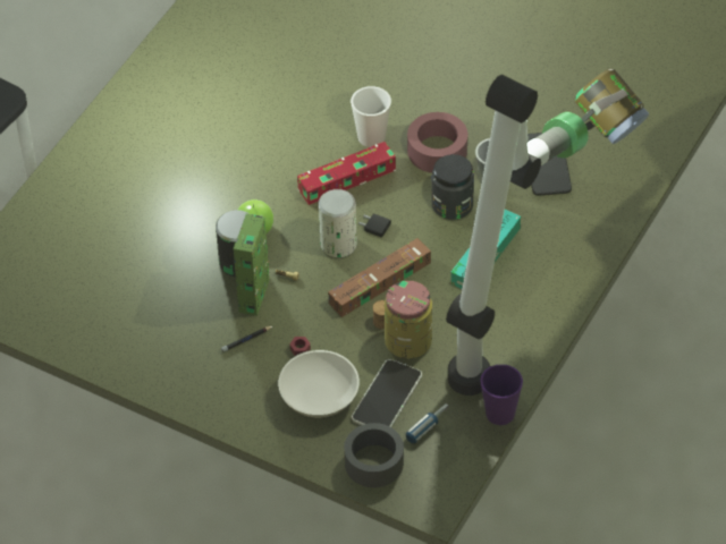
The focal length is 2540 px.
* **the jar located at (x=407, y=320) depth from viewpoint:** 4.4 m
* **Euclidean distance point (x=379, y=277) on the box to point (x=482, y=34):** 0.7 m
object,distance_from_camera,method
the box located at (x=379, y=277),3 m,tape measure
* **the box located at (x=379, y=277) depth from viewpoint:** 3 m
